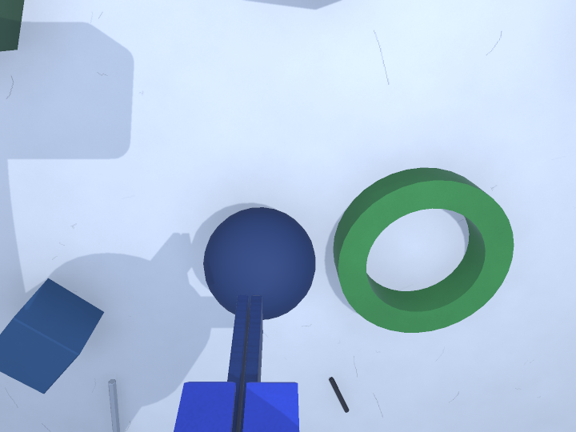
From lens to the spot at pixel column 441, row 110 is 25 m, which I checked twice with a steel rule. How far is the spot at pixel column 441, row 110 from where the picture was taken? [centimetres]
Roughly 25 centimeters. The 25 m figure must have the wrong number or unit.
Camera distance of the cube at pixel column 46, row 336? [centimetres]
25.5 centimeters
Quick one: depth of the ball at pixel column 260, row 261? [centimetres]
21.8 centimeters
